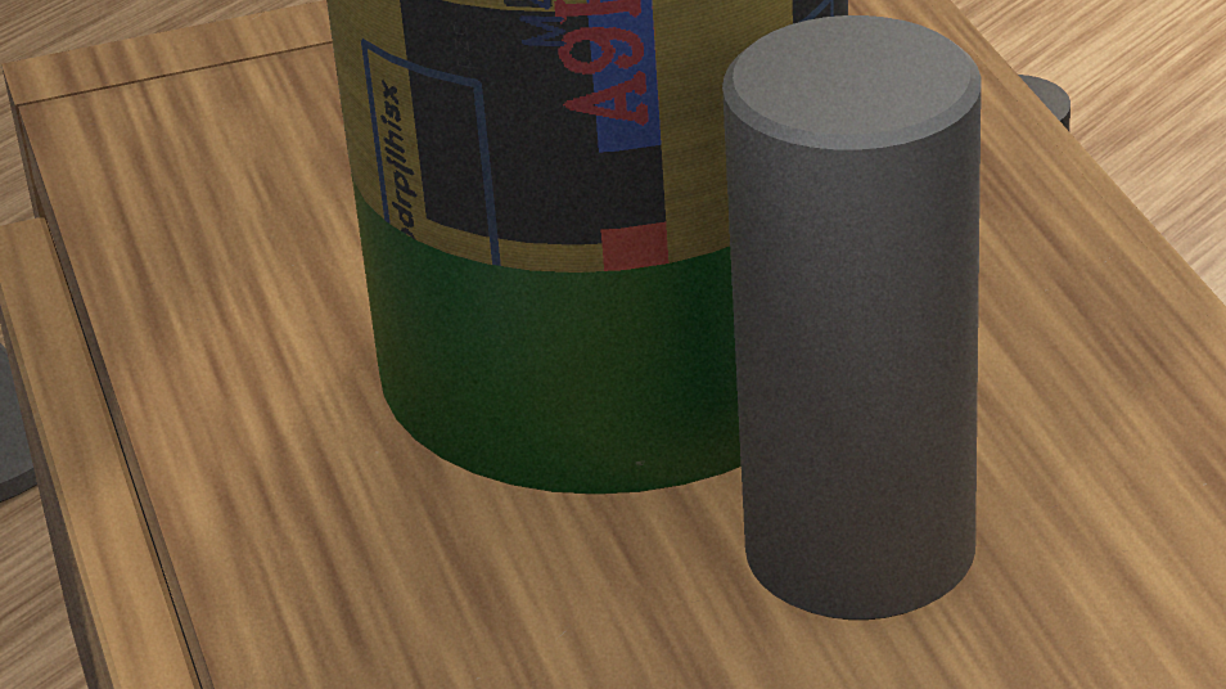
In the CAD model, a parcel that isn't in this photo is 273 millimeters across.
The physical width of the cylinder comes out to 33 millimeters.
